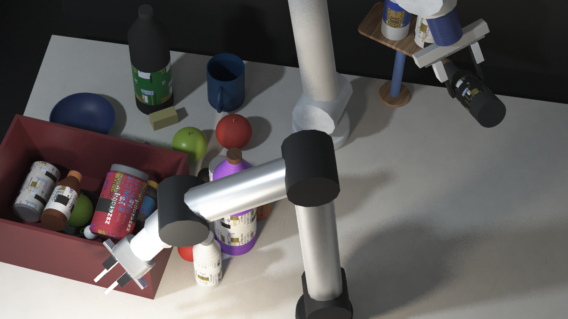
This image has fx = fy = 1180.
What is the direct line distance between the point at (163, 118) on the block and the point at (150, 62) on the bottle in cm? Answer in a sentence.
My estimate is 16cm.

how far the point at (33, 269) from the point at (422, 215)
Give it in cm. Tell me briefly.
About 84cm, straight-line.

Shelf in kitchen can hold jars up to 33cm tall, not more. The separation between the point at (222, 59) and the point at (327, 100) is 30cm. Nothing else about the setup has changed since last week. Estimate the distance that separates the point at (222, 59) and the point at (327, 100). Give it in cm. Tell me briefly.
30cm, as you mentioned.

